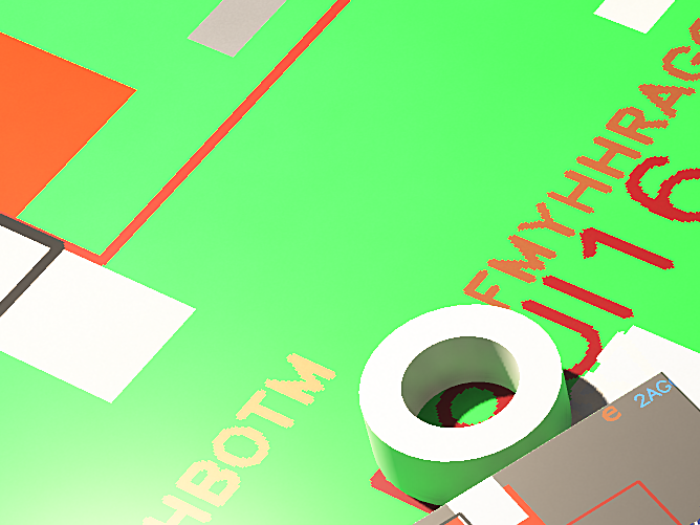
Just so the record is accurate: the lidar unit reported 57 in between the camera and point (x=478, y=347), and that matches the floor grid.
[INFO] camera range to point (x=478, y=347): 57 in
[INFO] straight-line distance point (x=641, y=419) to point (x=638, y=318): 6 in
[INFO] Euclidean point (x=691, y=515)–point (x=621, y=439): 1.5 in
